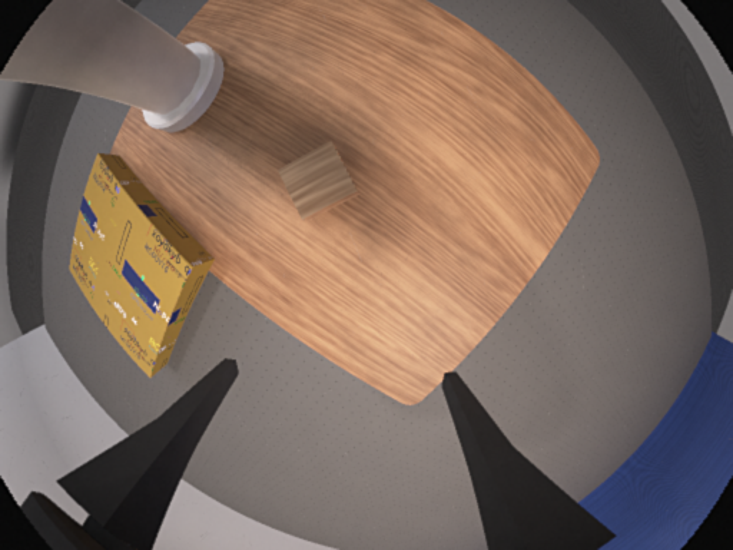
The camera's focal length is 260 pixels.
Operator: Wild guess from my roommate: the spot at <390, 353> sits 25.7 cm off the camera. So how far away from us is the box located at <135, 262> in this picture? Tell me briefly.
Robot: Roughly 16.3 cm from the viewpoint.
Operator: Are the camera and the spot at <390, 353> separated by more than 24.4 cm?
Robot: No
